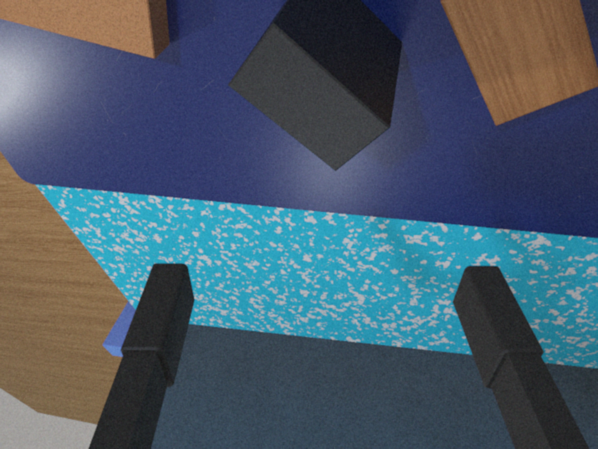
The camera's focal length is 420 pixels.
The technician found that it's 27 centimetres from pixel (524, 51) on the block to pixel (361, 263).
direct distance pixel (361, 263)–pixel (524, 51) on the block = 27 centimetres
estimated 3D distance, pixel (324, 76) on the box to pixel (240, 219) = 27 centimetres
